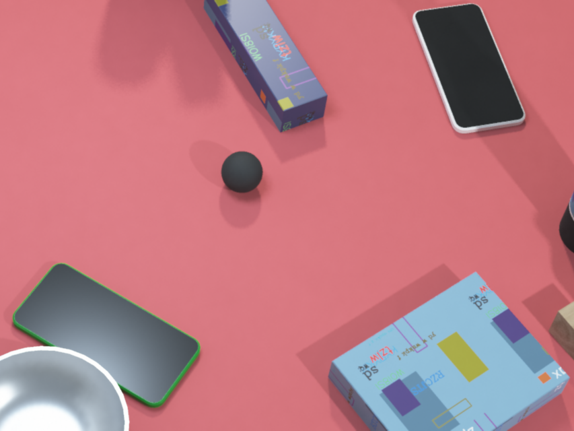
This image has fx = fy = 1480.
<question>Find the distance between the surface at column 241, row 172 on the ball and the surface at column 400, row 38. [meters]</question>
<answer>roughly 0.27 meters</answer>
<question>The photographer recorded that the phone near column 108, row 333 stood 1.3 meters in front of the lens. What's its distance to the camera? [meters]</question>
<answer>1.3 meters</answer>
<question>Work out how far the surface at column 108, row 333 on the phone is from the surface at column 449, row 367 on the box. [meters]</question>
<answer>roughly 0.3 meters</answer>
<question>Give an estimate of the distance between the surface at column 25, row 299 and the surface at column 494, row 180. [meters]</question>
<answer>roughly 0.46 meters</answer>
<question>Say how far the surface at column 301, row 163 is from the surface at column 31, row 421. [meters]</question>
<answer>roughly 0.37 meters</answer>
